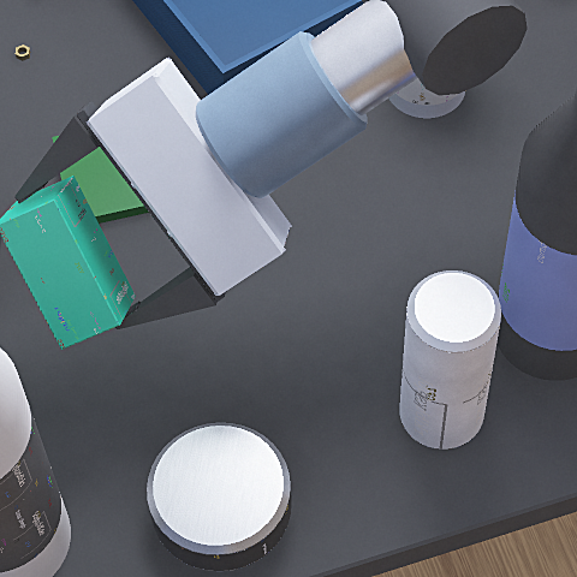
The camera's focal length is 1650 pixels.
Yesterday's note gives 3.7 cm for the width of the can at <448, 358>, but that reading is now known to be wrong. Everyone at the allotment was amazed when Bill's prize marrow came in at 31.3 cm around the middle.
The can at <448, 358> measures 5 cm across.
